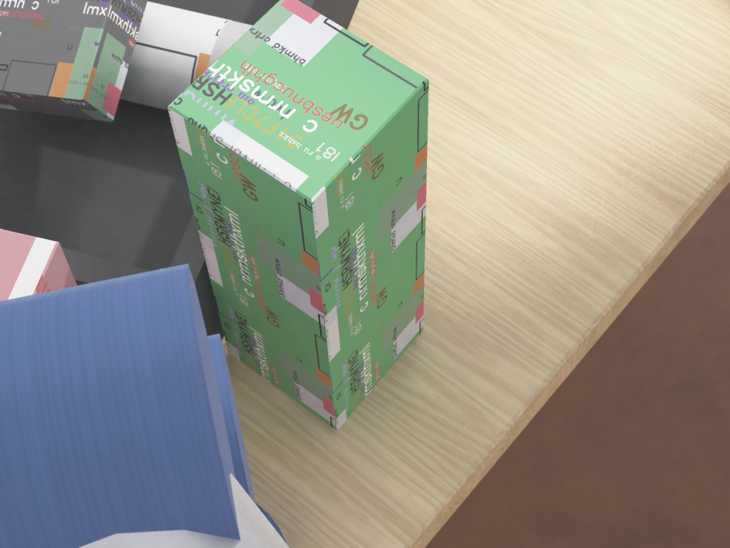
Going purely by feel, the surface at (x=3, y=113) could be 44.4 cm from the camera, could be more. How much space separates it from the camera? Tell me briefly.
I'd say 75.3 cm.
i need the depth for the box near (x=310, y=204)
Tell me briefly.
That's 48.5 cm.
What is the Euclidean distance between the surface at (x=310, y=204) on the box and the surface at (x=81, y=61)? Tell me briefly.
Approximately 23.1 cm.
